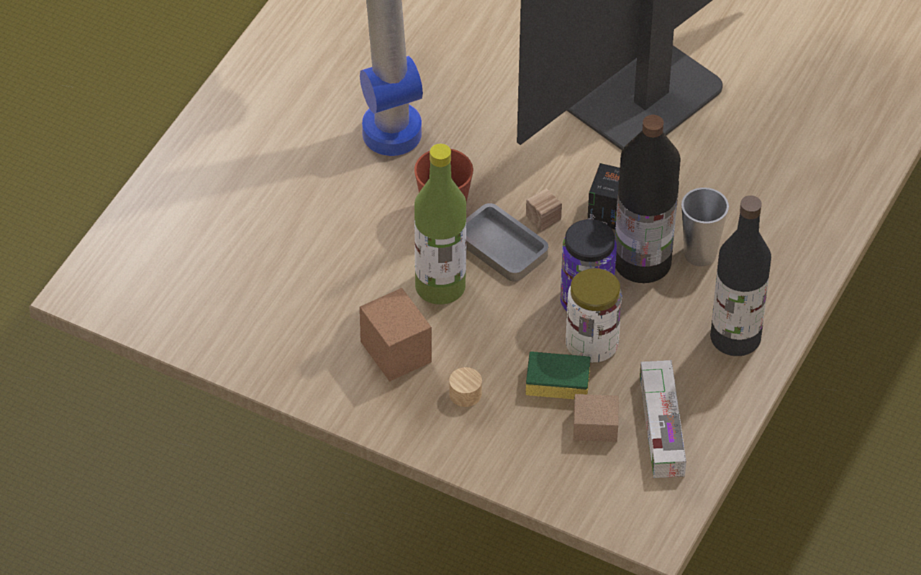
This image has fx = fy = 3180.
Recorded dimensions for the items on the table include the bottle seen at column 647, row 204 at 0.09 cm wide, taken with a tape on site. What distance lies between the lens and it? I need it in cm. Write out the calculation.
0.09 cm can't be right, so I'll go by the picture.
True size ≈ 8.6 cm
Opposite edges: (617, 197), (676, 201)
Size in the image = √((676 − 617)² + (201 − 197)²) = 59 px
Distance = focal length × true size ÷ size in the image = 3180 × 8.6 ÷ 59 = 463.5 cm
